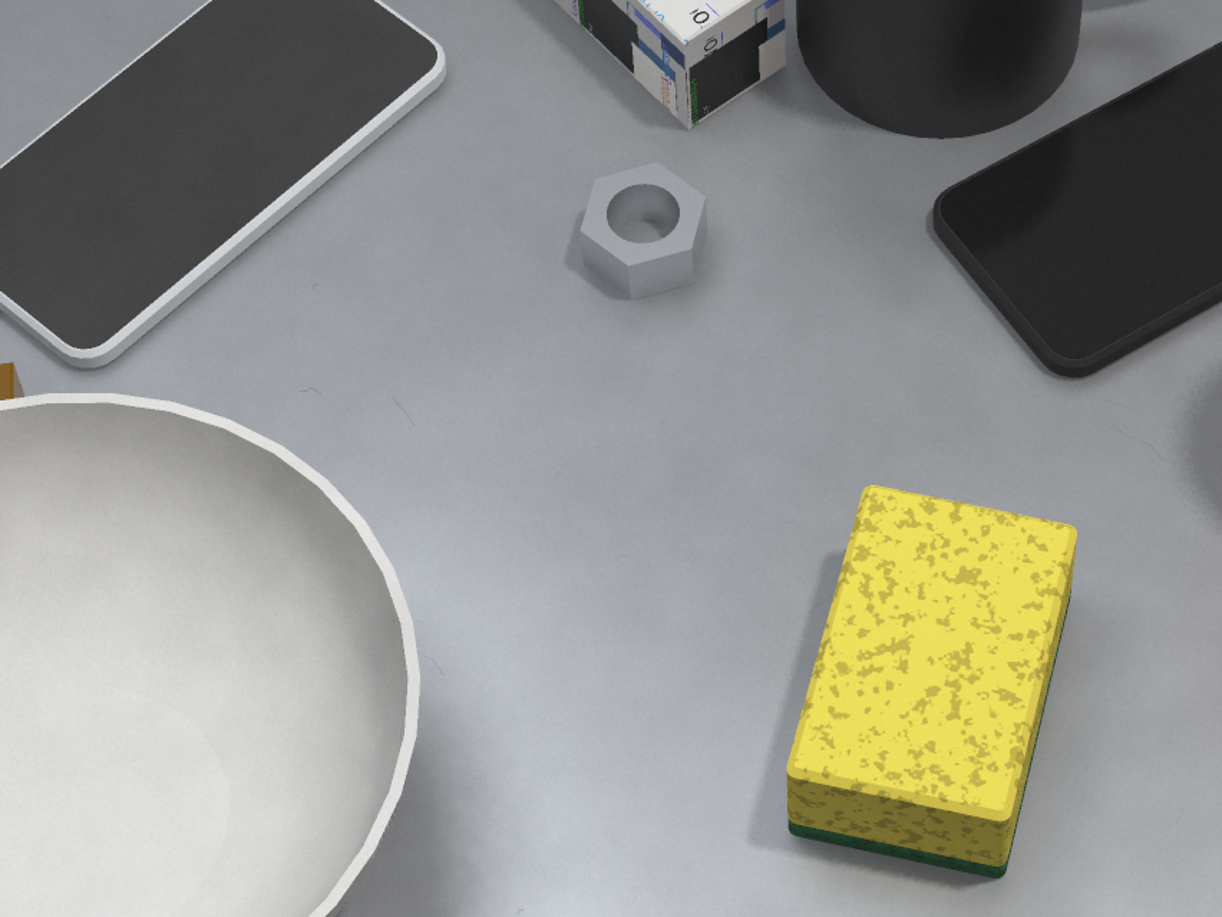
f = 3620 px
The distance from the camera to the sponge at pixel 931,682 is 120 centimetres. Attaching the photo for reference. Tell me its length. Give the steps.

Distance ≈ 120.0 cm (your figure)
Opposite edges: (888, 854), (970, 505)
Apparent size = √((970 - 888)² + (854 - 505)²) = 359 px
True size = distance · apparent size / focal length = 120.0 · 359 / 3620 = 11.9 cm
